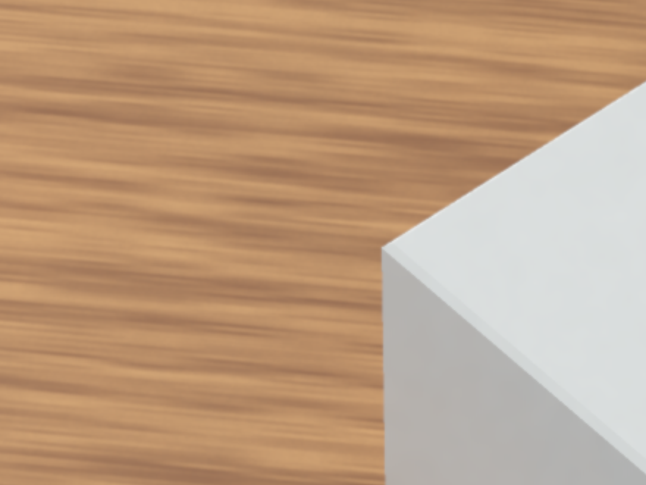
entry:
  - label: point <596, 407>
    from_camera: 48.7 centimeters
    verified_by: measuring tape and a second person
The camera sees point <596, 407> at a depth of 48.7 centimeters.
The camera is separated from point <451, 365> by 51.1 centimeters.
